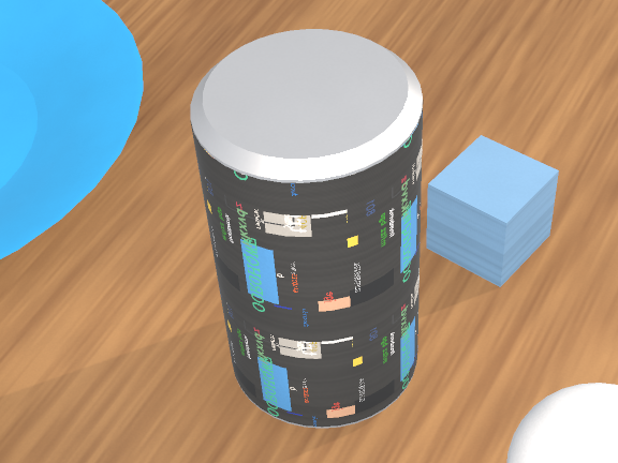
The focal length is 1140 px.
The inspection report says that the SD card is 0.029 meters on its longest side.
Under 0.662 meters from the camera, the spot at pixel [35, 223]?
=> Yes.
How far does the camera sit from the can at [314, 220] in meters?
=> About 0.312 meters.
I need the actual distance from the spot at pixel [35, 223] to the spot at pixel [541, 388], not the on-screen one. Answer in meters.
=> About 0.2 meters.
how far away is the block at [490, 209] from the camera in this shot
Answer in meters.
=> About 0.408 meters.
